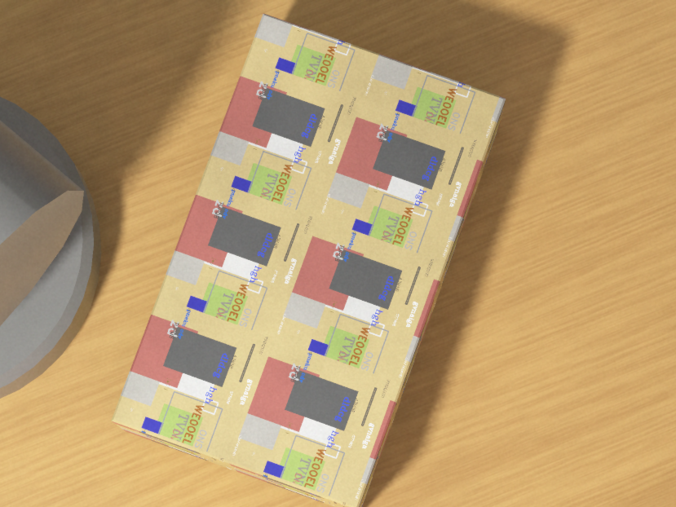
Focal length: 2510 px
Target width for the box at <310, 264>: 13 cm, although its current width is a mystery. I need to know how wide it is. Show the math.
Depth ≈ 98.0 cm
Endpoints: (186, 218), (433, 307)
Apparent span = √((433 - 186)² + (307 - 218)²) = 263 px
True span = depth × apparent span / focal length = 98.0 × 263 / 2510 = 10.3 cm
